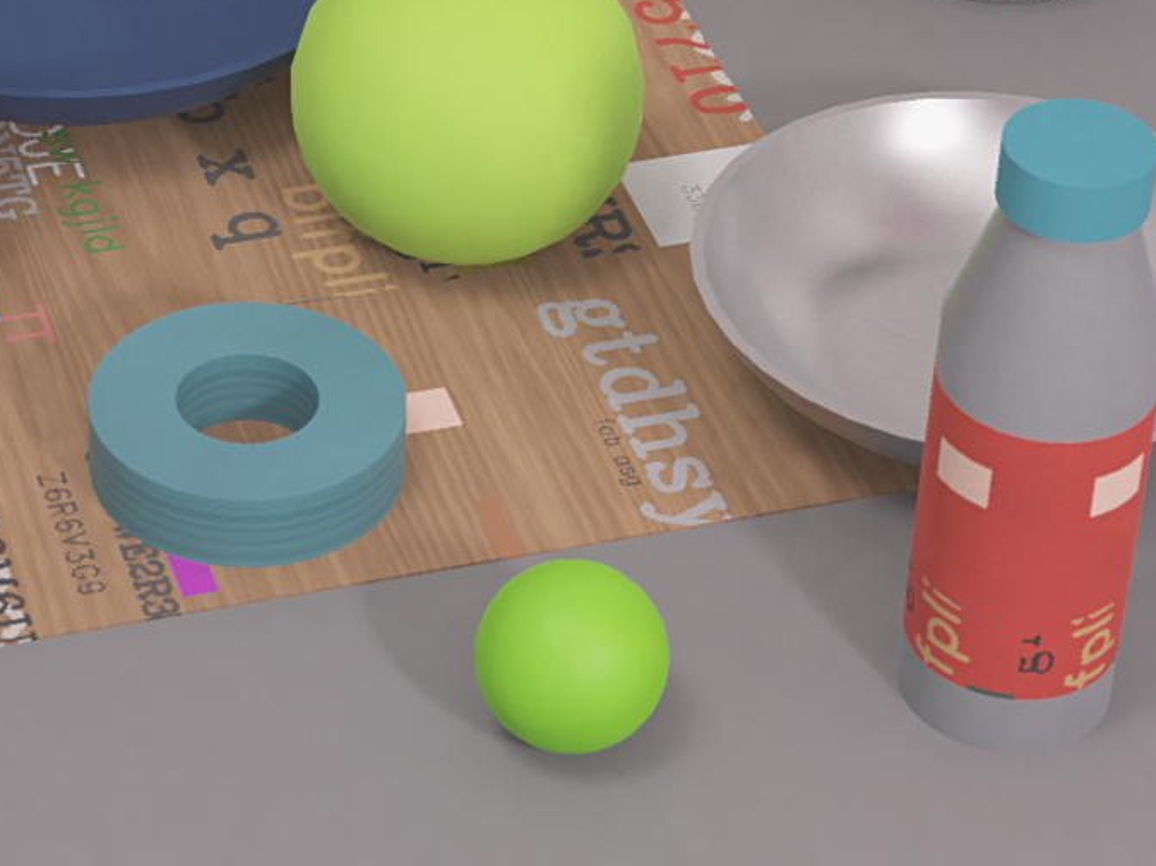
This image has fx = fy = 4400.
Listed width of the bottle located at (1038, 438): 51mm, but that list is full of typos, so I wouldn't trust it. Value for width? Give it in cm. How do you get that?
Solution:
Depth ~ 87.2 cm
Endpoints: (929, 411), (1152, 440)
Span in pixels = sqrt((1152 - 929)**2 + (440 - 411)**2) = 225 px
Real span = depth * span in pixels / focal length = 87.2 * 225 / 4400 = 4.5 cm
